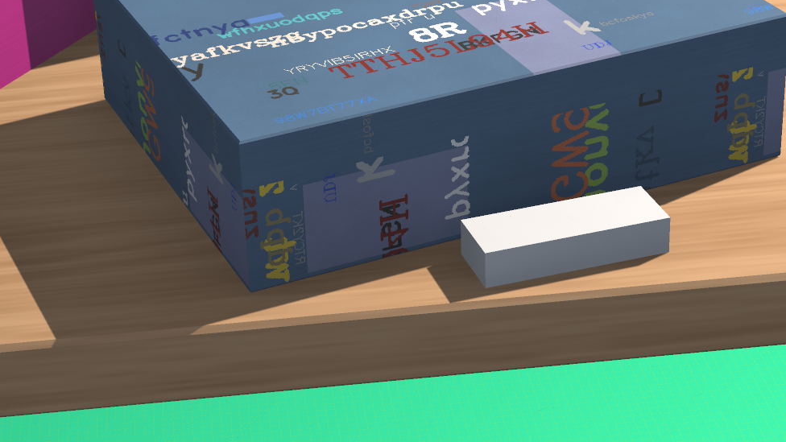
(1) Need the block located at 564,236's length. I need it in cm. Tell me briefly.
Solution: 7.4 cm, roughly.
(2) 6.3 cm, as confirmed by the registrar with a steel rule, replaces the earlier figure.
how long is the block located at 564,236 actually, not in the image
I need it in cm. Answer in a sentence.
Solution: It's 6.3 cm long.
